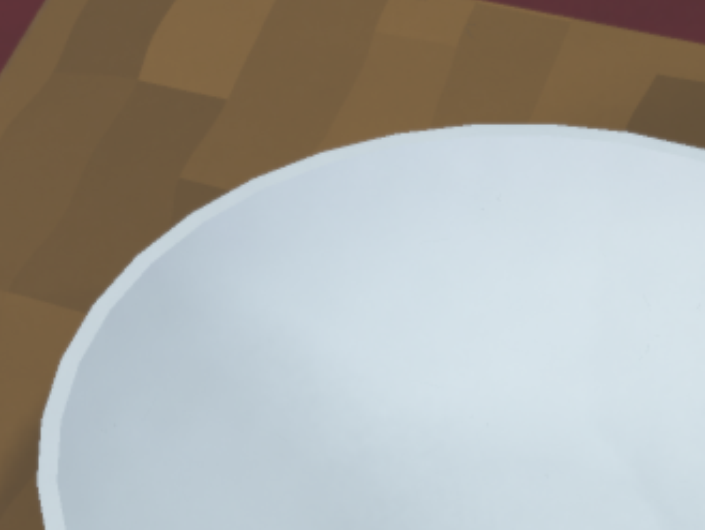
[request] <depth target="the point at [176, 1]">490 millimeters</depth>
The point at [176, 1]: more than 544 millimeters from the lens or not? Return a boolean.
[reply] False
